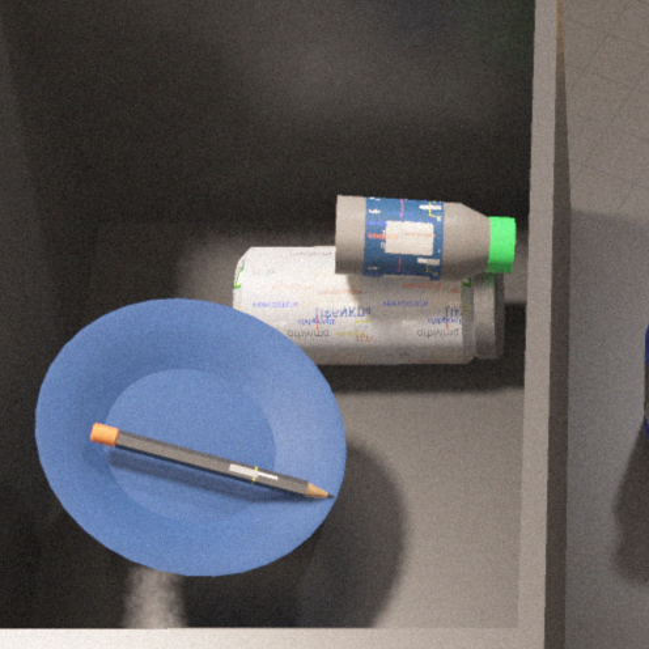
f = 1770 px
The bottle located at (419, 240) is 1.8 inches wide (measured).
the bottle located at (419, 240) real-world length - 4.1 inches
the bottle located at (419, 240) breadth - 1.8 inches
